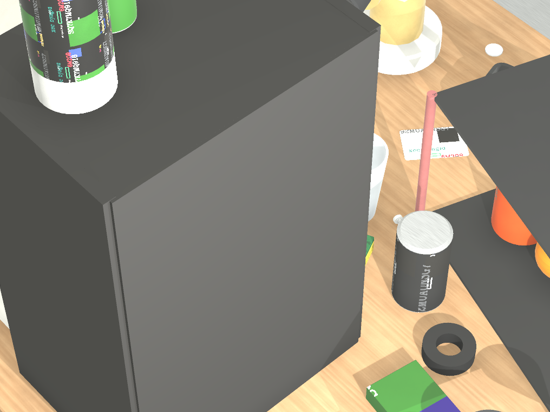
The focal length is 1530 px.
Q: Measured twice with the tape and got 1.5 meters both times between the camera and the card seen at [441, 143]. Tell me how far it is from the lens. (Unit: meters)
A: It's 1.5 meters away.
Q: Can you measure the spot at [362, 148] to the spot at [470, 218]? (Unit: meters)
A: It comes to 0.3 meters.
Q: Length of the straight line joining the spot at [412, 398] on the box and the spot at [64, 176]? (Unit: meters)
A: It comes to 0.4 meters.
